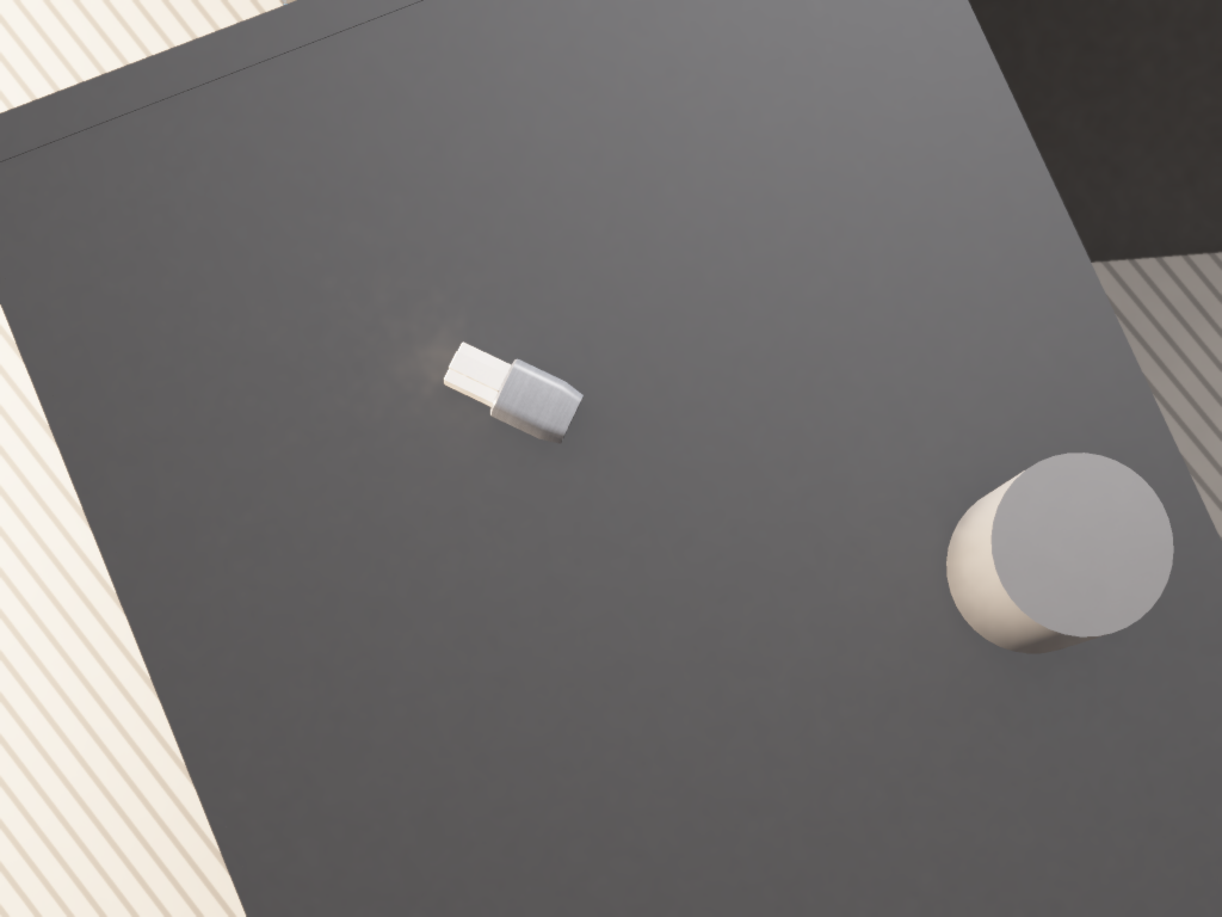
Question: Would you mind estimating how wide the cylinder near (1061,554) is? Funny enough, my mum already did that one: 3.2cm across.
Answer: According to the information above, 3.2cm.

